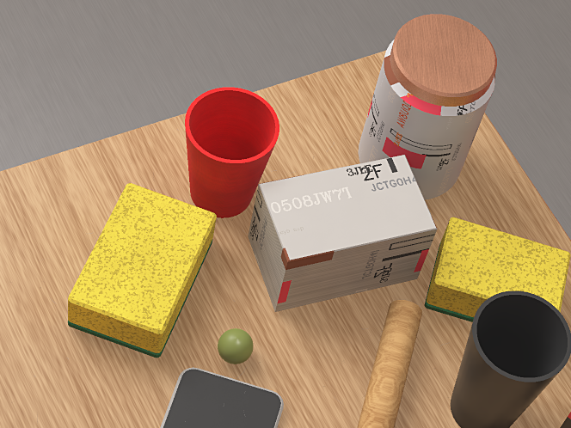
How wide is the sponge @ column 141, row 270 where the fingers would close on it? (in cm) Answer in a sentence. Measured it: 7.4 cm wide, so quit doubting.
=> It's 7.4 centimetres, as stated.
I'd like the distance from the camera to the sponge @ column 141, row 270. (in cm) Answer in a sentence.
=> The camera is 100.9 centimetres from the sponge @ column 141, row 270.
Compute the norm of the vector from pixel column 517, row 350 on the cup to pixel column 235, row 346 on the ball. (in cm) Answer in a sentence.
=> I get 19.8 centimetres.
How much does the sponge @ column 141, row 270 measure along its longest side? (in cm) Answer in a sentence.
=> It's 11.3 centimetres long.
